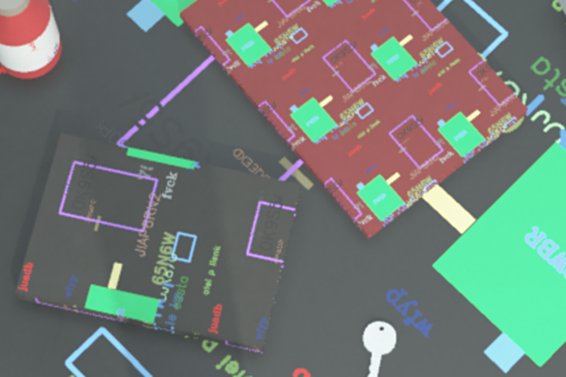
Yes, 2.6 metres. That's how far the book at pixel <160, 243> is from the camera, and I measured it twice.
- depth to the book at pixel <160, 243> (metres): 2.6
